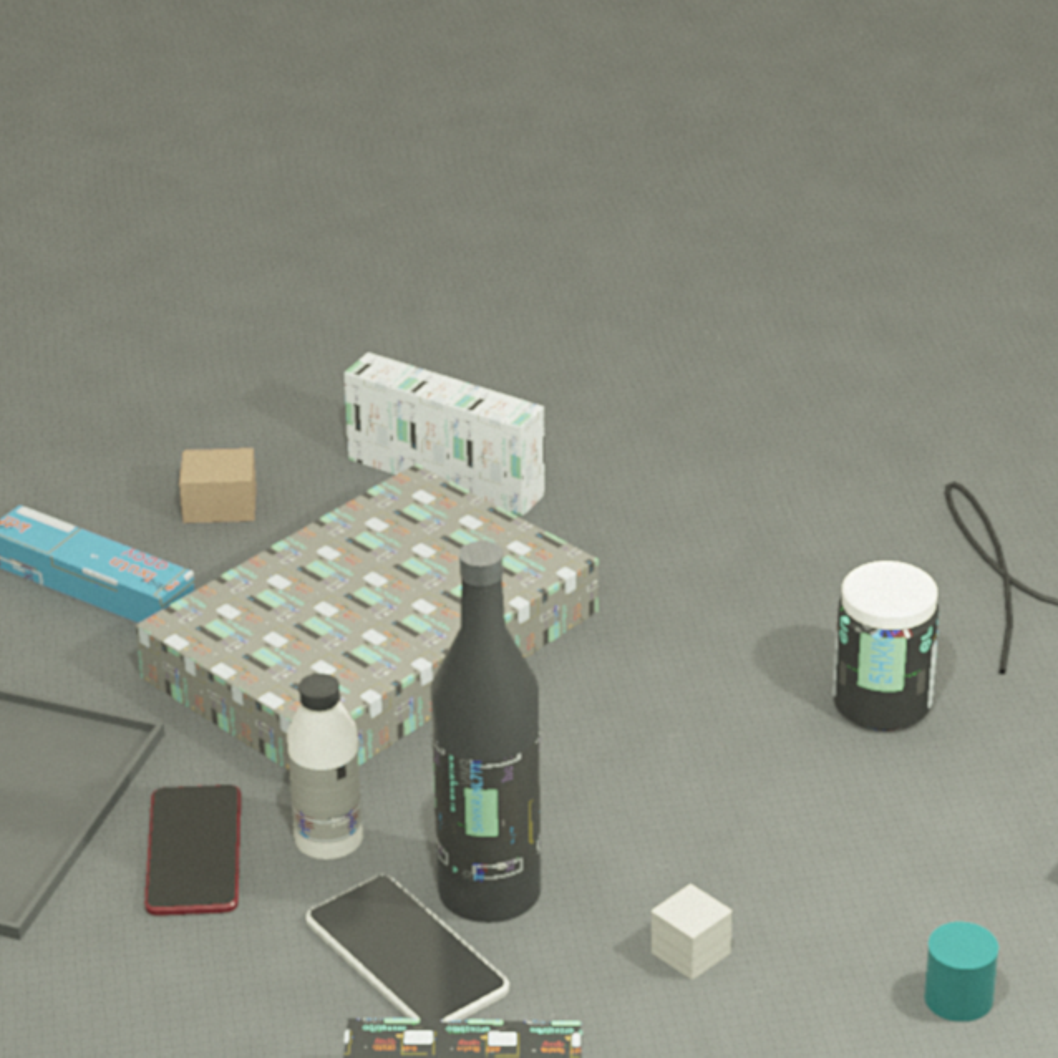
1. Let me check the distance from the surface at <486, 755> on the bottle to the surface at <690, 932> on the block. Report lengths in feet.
0.6 feet
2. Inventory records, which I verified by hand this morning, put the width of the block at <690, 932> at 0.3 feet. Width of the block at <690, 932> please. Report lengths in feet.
0.3 feet
